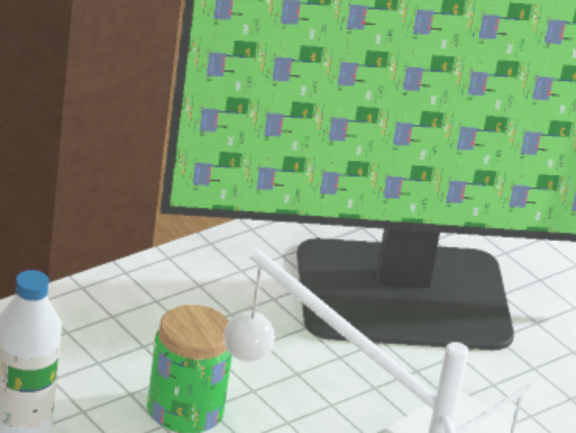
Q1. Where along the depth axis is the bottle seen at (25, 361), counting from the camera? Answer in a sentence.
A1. The camera is 2.29 m from the bottle seen at (25, 361).

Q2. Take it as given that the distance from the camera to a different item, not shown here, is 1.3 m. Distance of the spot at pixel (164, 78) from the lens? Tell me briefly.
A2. Estimated at 3.35 m.

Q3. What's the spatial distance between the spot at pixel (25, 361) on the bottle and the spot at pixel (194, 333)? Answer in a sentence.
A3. I get 0.16 m.

